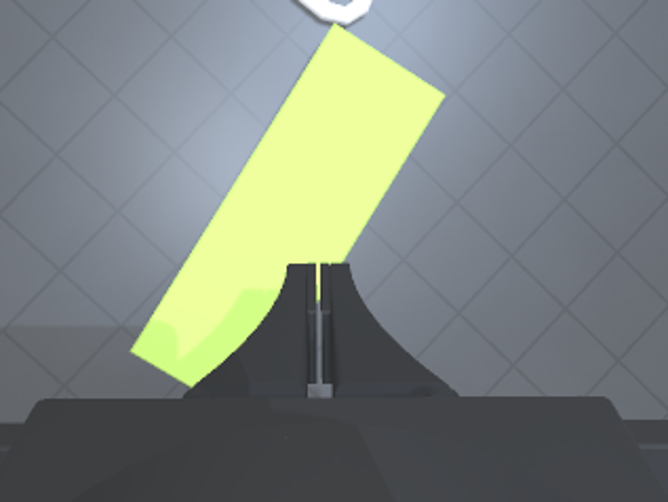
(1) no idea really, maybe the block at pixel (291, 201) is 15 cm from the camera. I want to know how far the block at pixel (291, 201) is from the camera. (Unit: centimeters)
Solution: 19.4 cm
